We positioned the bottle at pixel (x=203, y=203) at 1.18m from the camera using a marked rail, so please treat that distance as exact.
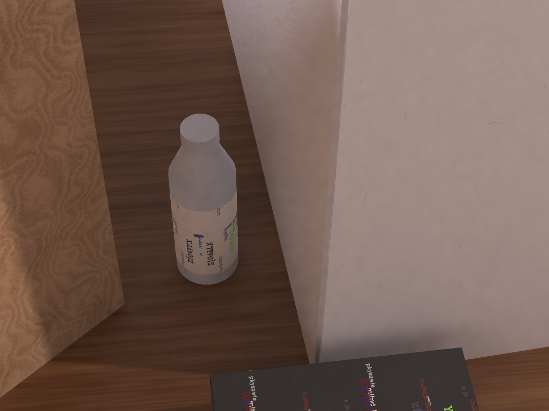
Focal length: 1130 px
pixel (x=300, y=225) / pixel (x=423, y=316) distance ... 0.16m
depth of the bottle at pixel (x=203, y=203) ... 1.18m
